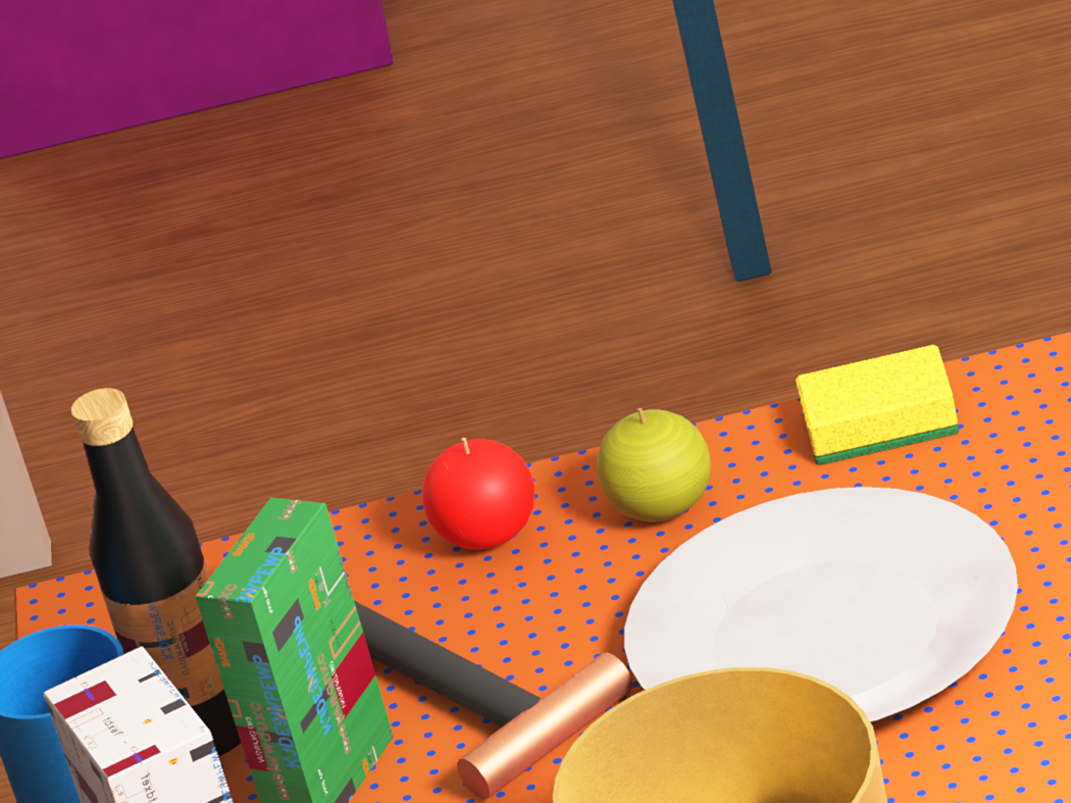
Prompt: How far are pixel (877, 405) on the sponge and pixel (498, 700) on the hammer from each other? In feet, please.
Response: 1 foot.

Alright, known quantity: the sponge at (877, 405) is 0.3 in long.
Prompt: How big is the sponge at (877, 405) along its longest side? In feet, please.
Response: Roughly 0.3 feet. The 0.3 in figure must have the wrong number or unit.

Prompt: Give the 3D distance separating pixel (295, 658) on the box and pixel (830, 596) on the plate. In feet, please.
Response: 1.1 feet.

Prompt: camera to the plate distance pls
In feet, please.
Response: 8.6 feet.

